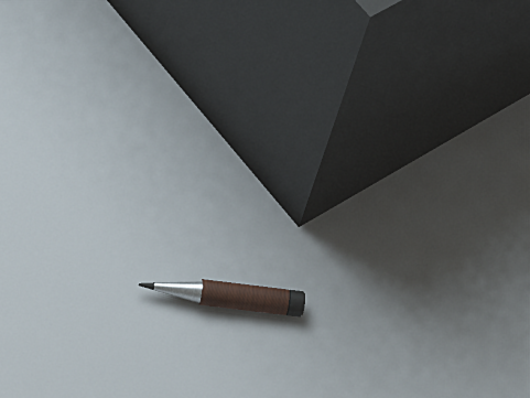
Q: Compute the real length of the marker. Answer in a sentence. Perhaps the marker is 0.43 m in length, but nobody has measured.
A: The overall length of the marker works out to 0.1 m.
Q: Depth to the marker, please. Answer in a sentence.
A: Seen from the camera, the marker lies at a depth of 1.29 m.
